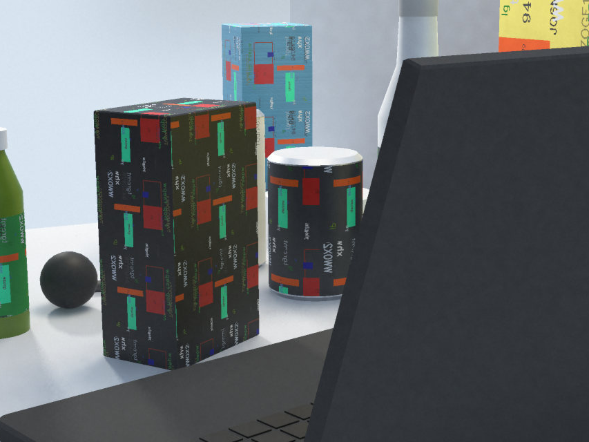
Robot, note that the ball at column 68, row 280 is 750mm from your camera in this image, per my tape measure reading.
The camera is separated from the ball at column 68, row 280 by 750mm.
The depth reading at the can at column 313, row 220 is 767mm.
